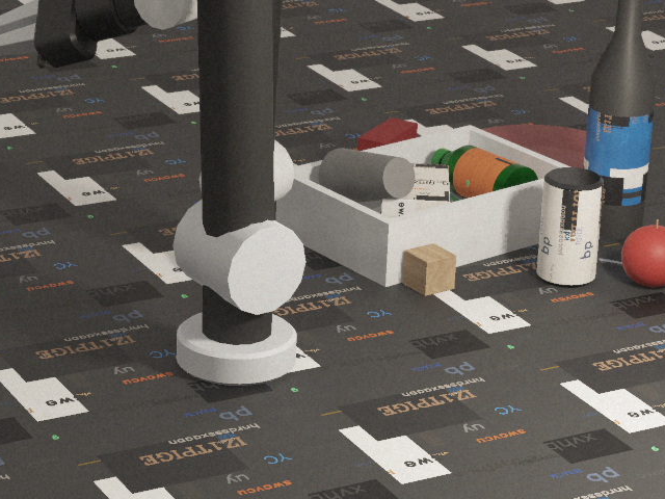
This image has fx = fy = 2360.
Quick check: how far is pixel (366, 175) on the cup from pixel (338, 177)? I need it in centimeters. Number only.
5

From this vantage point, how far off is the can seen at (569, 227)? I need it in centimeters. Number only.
261

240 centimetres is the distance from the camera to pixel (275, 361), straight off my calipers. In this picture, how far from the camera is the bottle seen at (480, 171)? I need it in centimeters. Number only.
280

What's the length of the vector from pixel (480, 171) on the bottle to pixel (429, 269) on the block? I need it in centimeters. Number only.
22

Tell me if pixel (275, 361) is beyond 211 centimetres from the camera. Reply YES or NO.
YES.

